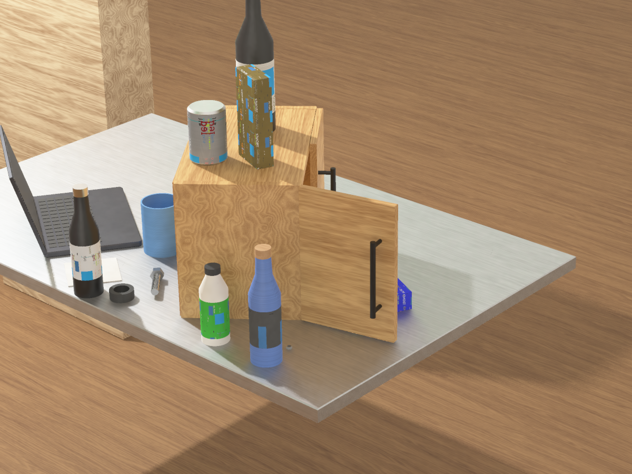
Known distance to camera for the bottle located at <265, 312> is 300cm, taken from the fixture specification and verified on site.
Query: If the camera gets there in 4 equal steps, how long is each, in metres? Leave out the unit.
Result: 0.75
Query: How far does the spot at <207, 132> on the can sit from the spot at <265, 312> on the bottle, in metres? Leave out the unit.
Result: 0.4
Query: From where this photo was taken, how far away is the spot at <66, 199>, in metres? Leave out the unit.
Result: 3.75
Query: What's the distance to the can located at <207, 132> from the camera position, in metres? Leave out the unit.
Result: 3.16
